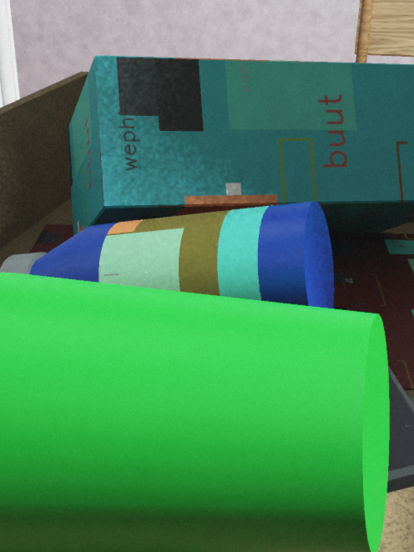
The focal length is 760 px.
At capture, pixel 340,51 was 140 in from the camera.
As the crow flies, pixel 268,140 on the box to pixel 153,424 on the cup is 7.8 in.
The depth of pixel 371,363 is 6.5 in.
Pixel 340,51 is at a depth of 140 in.
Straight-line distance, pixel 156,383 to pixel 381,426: 2.3 in.
